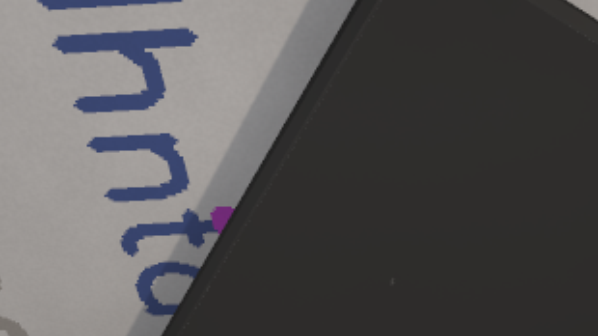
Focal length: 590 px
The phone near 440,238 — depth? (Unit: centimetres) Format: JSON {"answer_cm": 9.5}
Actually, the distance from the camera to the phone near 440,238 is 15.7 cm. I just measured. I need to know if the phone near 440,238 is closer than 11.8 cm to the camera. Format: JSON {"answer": false}
